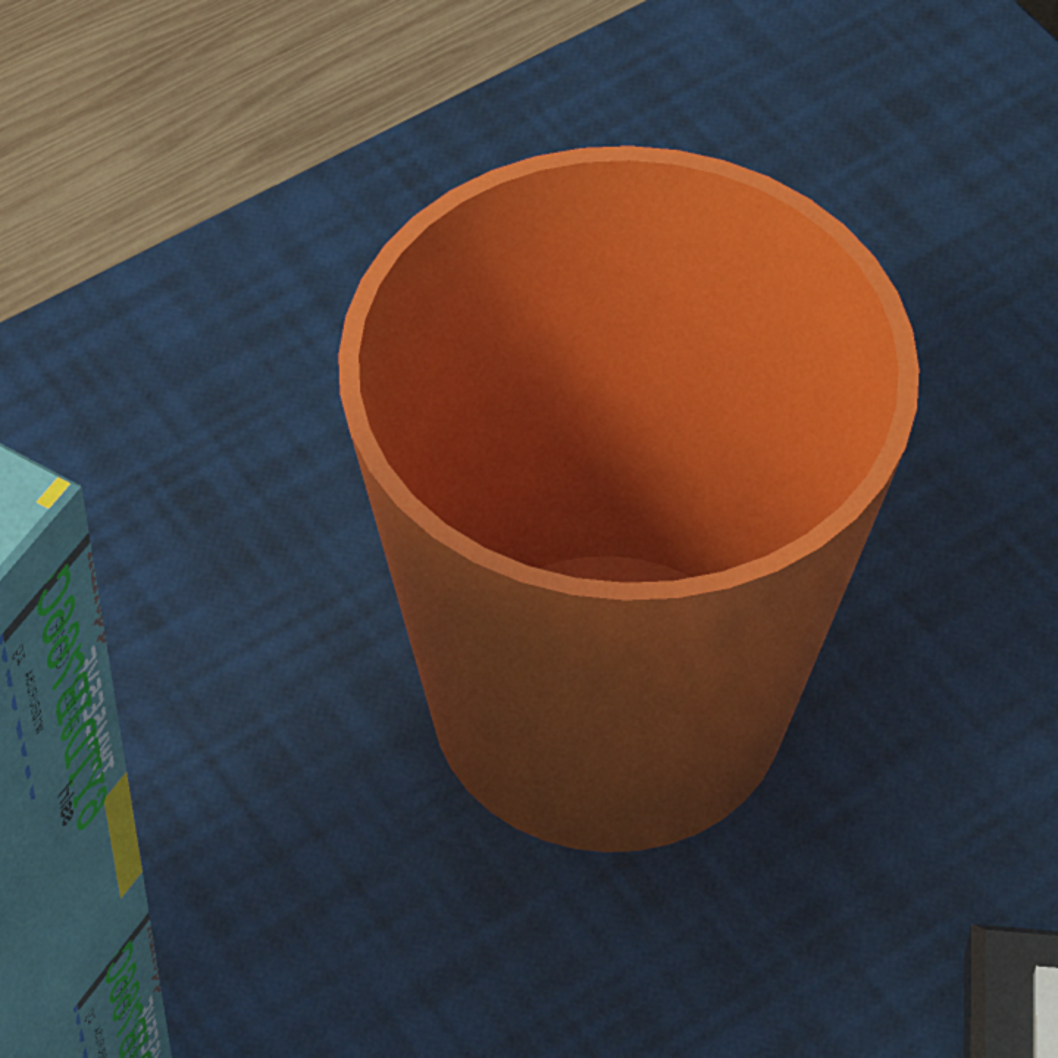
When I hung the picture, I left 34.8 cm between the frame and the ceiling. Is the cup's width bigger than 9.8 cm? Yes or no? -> No
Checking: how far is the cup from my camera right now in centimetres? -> 57.9 cm
